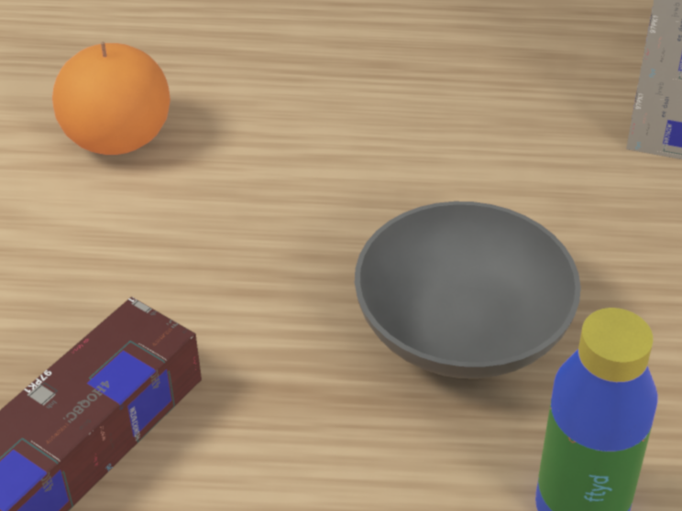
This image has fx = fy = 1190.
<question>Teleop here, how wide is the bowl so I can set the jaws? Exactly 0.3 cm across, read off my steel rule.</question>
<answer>About 12.1 cm, going by the photo. Is 0.3 cm a typo?</answer>
